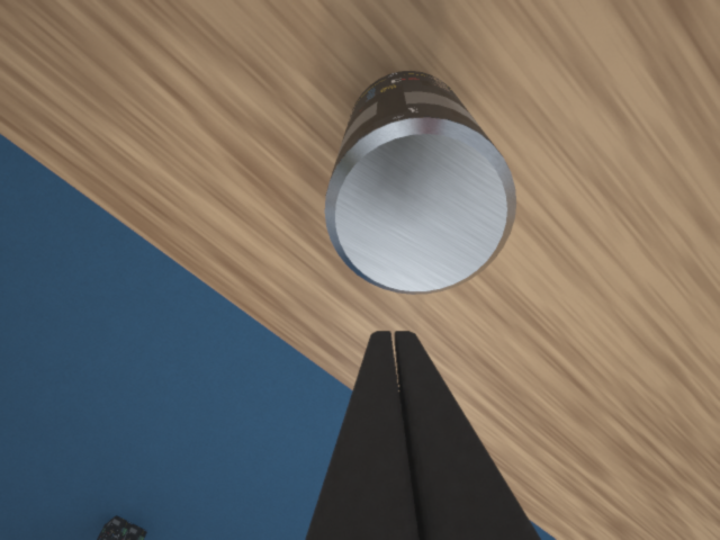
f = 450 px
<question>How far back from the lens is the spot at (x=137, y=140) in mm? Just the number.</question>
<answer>270</answer>
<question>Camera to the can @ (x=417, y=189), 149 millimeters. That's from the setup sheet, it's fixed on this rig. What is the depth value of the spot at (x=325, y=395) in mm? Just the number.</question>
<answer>1405</answer>
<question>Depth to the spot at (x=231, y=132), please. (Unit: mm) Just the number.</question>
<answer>264</answer>
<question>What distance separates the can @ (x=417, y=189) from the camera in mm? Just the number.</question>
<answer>149</answer>
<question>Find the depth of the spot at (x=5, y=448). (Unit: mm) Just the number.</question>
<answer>1616</answer>
